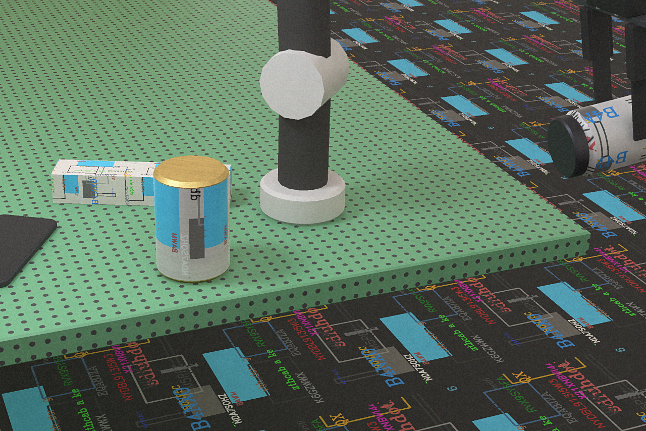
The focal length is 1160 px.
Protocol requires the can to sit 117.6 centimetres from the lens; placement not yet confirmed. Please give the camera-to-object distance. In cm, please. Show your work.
True size ~ 7.2 cm
Endpoints: (155, 220), (229, 218)
Size in the image = sqrt((229 - 155)**2 + (220 - 218)**2) = 74 px
Depth = focal length * true size / size in the image = 1160 * 7.2 / 74 = 112.9 cm
